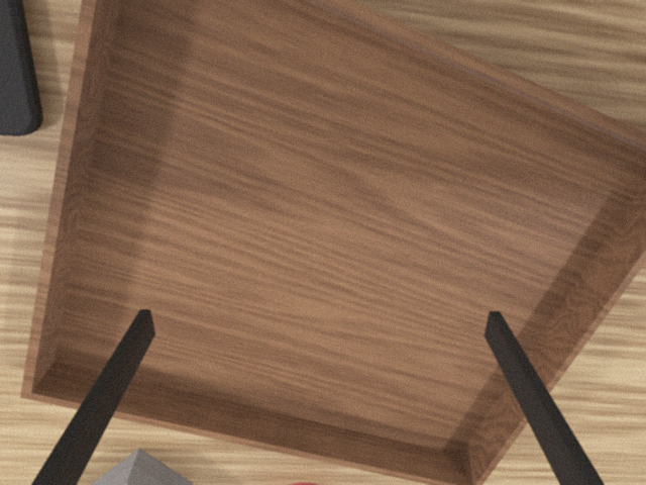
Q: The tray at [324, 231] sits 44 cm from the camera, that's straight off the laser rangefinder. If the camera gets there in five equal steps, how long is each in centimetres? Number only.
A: 8.8
